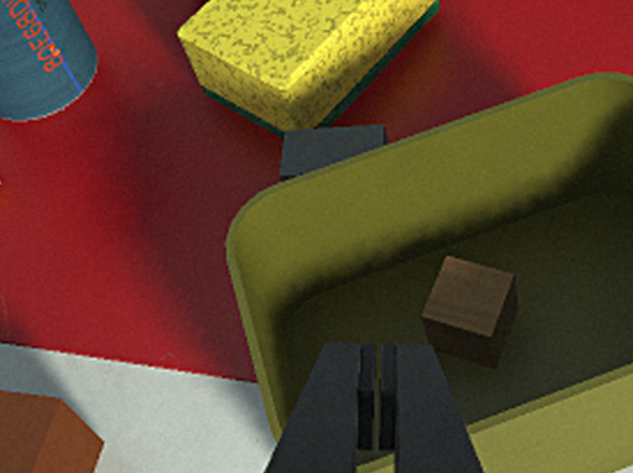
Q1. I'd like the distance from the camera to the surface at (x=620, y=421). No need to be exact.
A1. 28 centimetres.

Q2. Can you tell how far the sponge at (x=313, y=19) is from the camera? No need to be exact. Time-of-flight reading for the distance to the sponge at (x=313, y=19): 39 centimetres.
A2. 39 centimetres.

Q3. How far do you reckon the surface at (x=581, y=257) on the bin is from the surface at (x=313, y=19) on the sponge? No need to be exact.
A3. 14 centimetres.

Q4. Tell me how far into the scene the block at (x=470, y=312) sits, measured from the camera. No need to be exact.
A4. 32 centimetres.

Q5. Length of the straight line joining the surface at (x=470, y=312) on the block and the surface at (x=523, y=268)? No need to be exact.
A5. 4 centimetres.

